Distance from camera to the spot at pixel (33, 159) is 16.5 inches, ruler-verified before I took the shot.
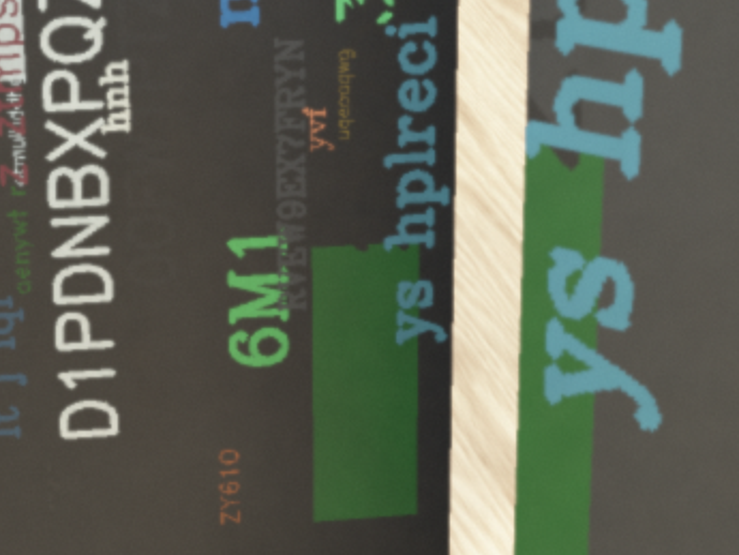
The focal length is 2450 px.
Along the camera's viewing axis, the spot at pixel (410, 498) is 18.1 inches out.
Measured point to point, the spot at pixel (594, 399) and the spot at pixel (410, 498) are 5 inches apart.
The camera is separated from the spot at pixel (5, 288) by 16.9 inches.
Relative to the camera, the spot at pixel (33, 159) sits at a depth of 16.5 inches.
